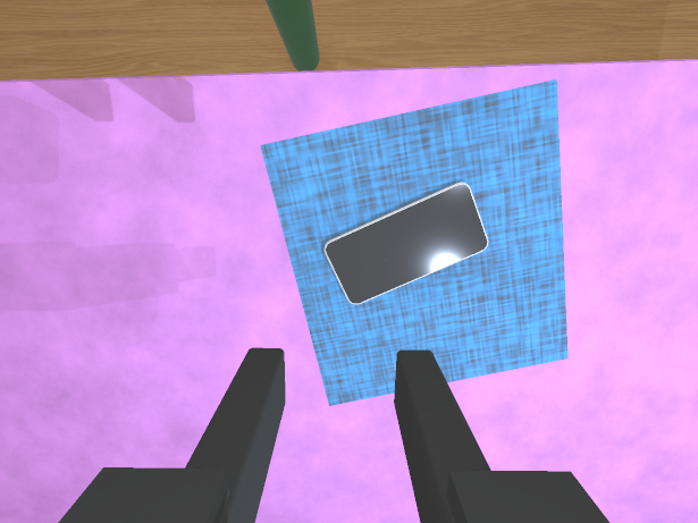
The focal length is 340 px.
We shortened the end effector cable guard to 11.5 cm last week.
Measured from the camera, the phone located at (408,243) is 35 cm away.
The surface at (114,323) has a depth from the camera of 37.1 cm.
